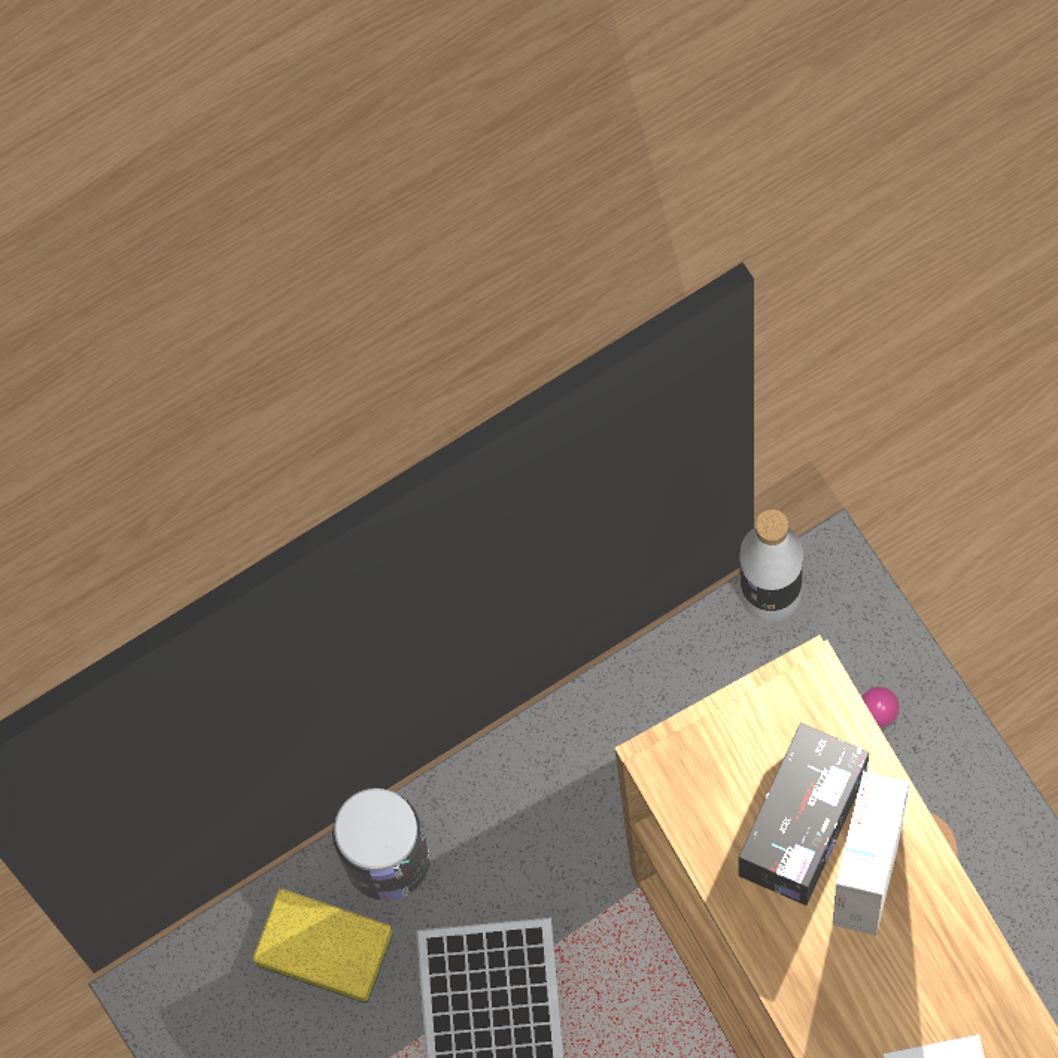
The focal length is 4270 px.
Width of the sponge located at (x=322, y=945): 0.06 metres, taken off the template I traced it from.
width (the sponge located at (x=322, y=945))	0.06 metres.
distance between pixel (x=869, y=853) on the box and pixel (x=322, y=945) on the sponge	0.65 metres.
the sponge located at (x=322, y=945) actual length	0.09 metres.
